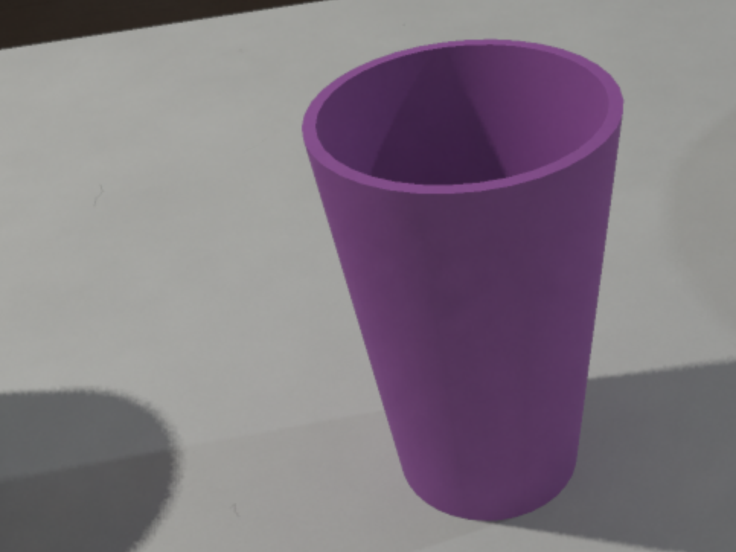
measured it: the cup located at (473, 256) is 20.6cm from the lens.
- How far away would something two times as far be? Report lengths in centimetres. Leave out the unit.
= 41.2
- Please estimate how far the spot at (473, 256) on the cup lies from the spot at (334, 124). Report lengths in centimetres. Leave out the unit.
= 5.2
